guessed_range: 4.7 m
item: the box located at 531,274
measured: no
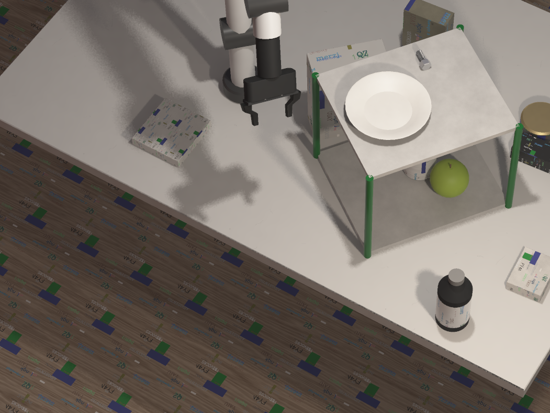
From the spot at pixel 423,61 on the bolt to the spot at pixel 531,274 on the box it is 0.46 m.
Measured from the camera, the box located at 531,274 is 3.42 m away.
